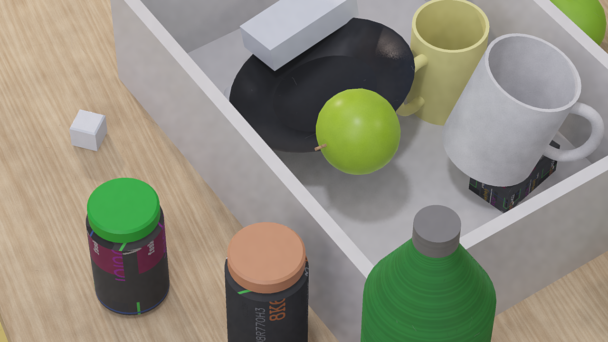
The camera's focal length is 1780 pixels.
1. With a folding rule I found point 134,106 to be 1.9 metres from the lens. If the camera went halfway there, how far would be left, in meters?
That comes to 0.95 metres.
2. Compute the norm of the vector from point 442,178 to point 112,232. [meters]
It comes to 0.38 metres.
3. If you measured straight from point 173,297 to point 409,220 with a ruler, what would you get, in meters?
0.25 metres
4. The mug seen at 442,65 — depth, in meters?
Depth: 1.81 metres.
